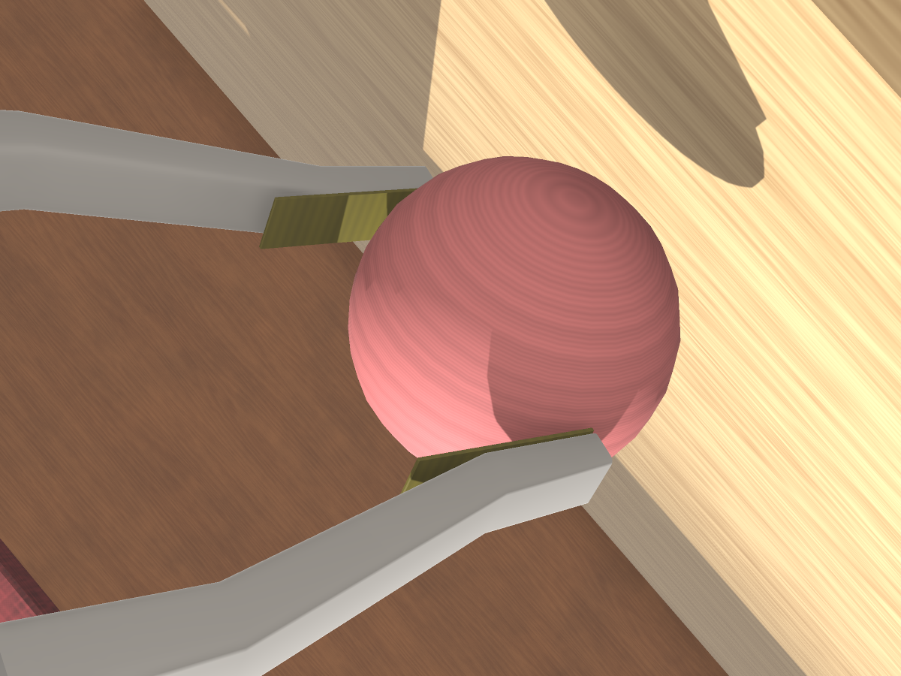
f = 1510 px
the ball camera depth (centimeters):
27
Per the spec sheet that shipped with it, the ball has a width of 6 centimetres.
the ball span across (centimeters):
6
